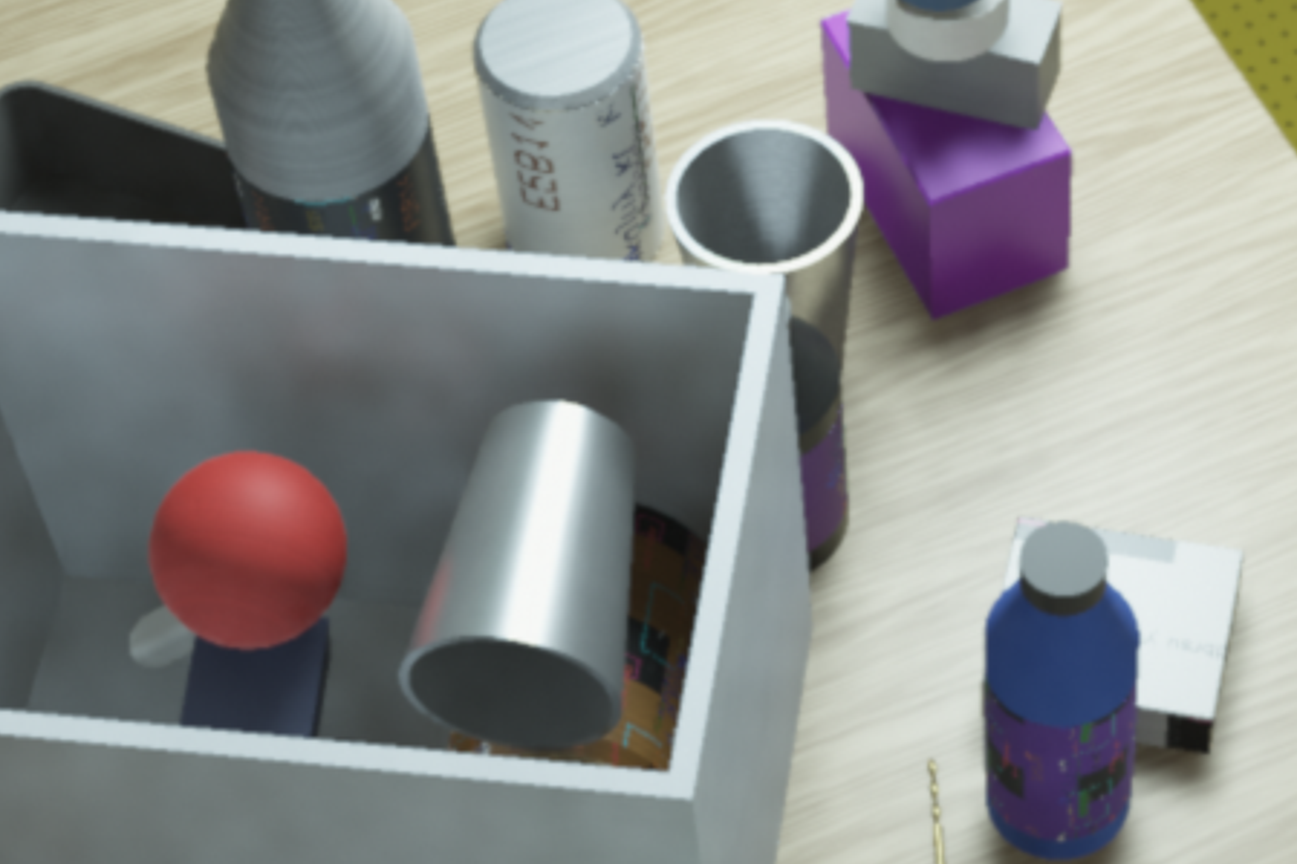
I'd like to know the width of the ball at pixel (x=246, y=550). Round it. Close to 6 cm.
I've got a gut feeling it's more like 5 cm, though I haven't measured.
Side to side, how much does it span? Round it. About 6 cm.
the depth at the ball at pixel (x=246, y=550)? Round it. I'd estimate 118 cm.
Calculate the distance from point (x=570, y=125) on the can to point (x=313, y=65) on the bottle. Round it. Roughly 14 cm.
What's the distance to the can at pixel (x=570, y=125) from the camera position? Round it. Roughly 137 cm from the viewpoint.
